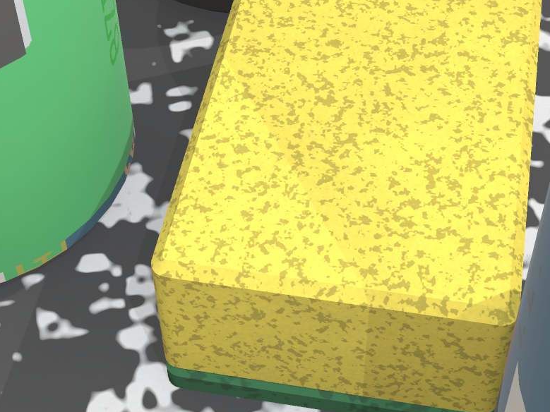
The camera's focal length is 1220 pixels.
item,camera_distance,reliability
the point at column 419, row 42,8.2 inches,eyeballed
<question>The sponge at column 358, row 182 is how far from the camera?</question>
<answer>About 8.2 inches</answer>
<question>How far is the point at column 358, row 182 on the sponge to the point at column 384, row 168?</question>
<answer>About 0.2 inches</answer>
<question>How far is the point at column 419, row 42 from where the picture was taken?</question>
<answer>About 9 inches</answer>
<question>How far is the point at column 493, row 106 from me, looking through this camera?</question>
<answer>About 8.6 inches</answer>
